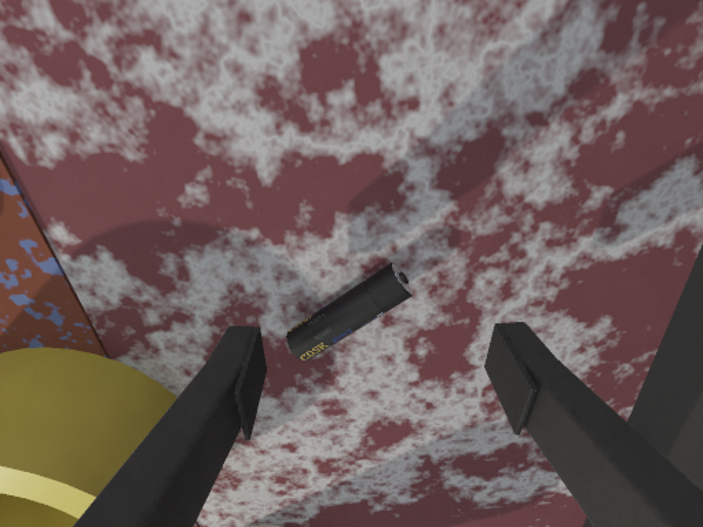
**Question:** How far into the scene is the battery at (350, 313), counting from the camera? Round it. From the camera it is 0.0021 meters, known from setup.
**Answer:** That 0.0021 meters doesn't fit this picture. I'd estimate 0.13 meters.

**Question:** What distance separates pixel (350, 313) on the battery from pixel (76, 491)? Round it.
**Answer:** roughly 0.1 meters

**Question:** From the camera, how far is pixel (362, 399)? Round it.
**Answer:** roughly 0.17 meters

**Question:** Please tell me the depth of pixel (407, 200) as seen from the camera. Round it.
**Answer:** roughly 0.12 meters

